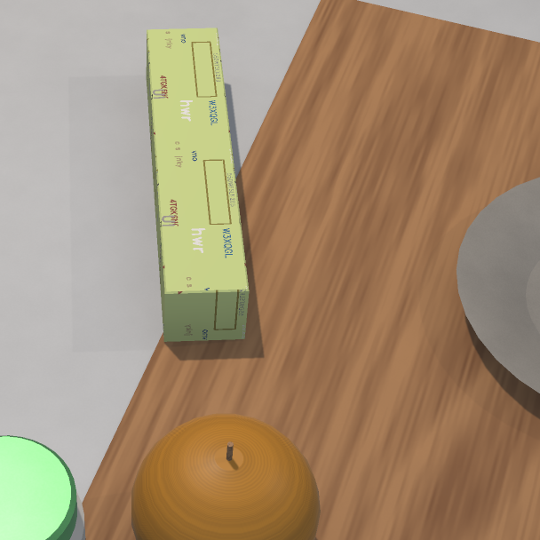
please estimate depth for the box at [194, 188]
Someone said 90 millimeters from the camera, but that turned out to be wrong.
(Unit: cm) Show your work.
Actual size ≈ 4.3 cm
Opposite edges: (154, 187), (235, 181)
Size in the image = √((235 − 154)² + (187 − 181)²) = 81 px
Focal length ≈ 1430 px
Depth = focal length × actual size / size in the image = 1430 × 4.3 / 81 = 75.9 cm
